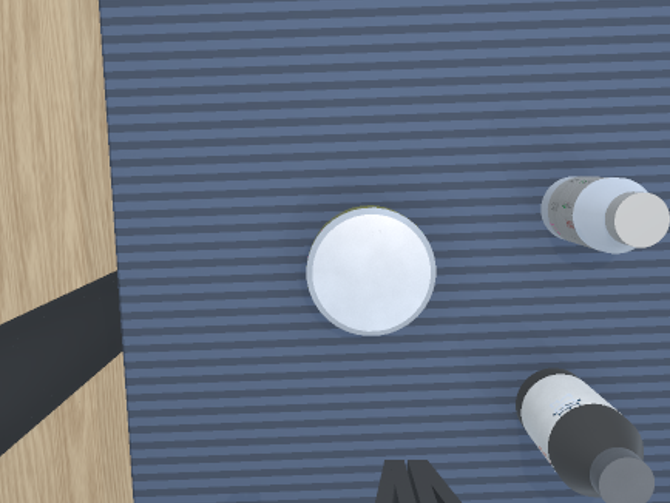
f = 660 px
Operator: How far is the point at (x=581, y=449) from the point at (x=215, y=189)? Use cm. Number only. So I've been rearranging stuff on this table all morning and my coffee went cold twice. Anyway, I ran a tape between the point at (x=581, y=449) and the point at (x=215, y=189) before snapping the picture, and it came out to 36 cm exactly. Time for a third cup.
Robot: 36
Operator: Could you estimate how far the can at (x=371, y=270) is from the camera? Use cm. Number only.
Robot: 54.6
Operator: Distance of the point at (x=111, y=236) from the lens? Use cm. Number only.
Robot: 147.7
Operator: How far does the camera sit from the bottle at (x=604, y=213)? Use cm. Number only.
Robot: 47.1
